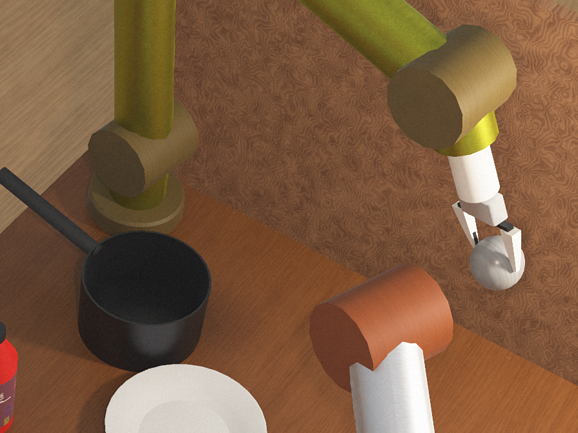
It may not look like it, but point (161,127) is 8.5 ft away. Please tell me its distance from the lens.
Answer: 8.5 ft
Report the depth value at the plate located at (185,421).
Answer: about 8.1 ft
